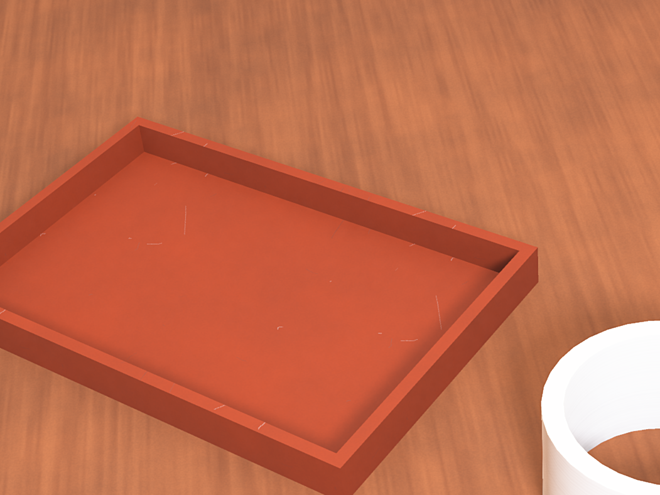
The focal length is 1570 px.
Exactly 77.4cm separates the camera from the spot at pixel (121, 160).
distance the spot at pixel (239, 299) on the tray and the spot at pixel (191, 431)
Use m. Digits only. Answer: 0.081
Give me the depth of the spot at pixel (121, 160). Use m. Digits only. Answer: 0.774
